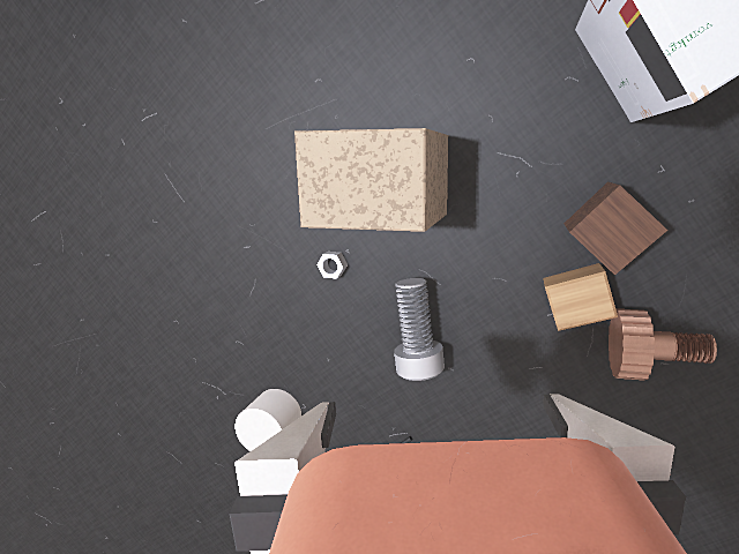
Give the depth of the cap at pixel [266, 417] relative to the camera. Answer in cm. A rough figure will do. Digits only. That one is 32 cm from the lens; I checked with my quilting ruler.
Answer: 32
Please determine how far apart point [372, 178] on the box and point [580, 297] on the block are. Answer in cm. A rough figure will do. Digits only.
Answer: 13
